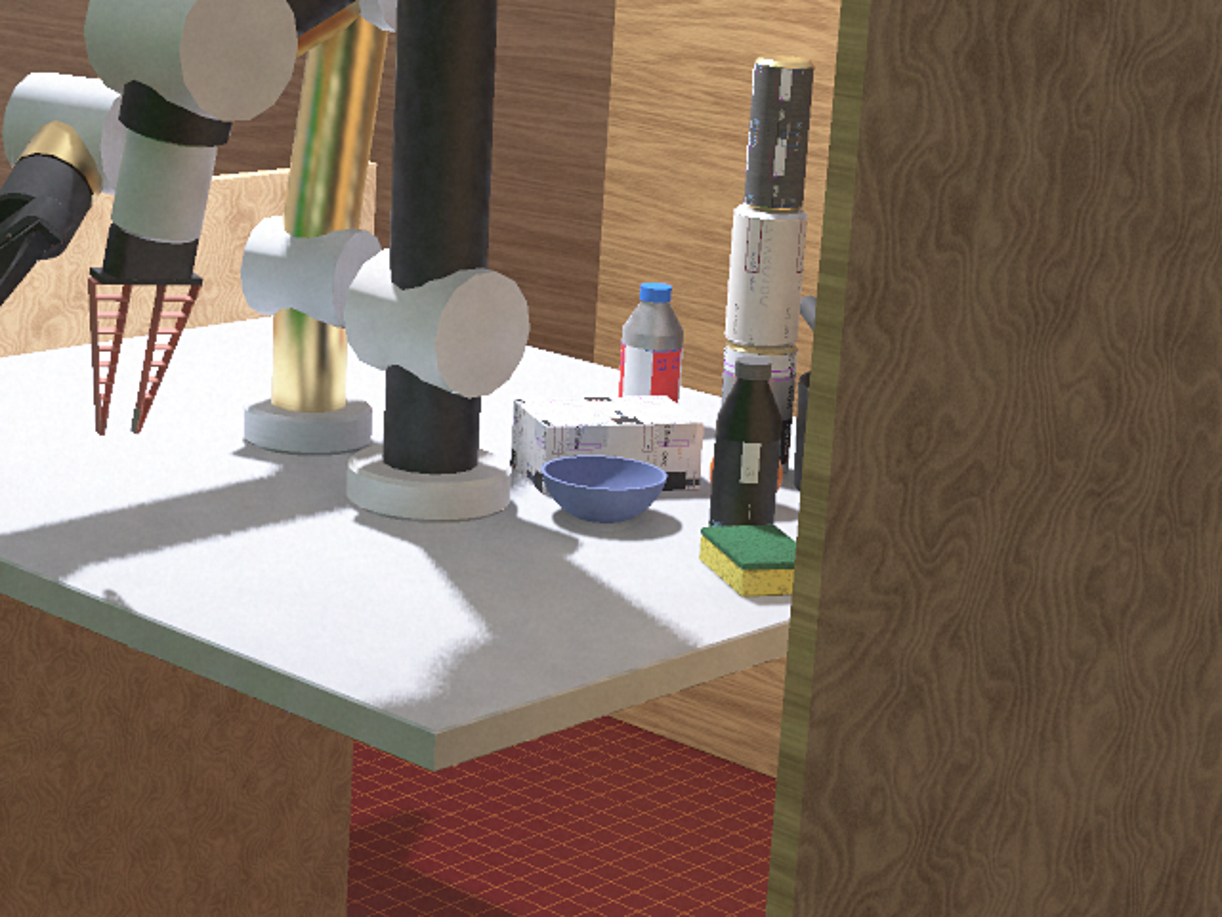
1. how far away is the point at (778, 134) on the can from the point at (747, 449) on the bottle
0.32 meters.
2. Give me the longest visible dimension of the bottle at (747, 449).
0.14 meters.
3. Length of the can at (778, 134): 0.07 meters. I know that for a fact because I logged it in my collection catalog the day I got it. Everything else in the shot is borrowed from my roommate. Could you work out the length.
0.07 meters.
